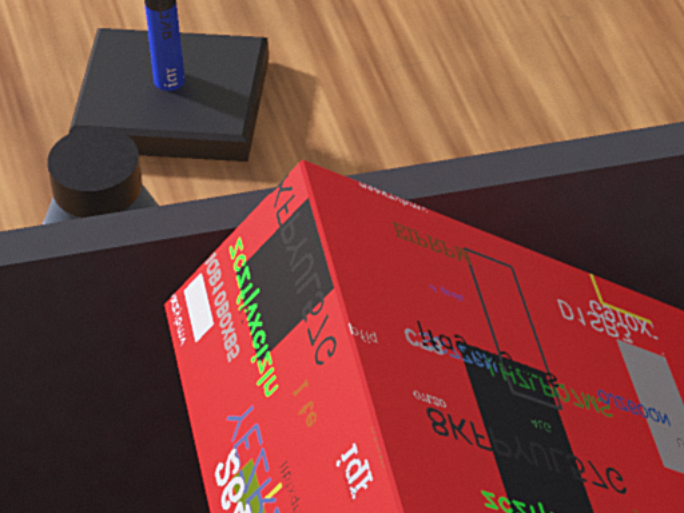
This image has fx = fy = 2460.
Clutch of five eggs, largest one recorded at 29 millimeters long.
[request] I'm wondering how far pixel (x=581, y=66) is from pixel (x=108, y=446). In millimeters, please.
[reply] 369
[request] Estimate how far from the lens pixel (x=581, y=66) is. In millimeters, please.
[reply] 1008
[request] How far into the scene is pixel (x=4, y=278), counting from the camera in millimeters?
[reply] 648
